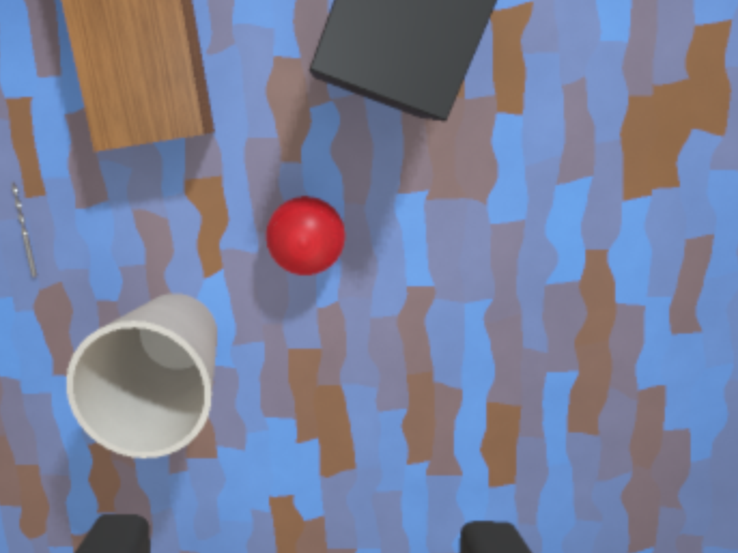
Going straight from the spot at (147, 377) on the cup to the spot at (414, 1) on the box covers 9 inches.
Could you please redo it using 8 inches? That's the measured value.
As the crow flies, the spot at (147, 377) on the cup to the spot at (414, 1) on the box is 8 inches.
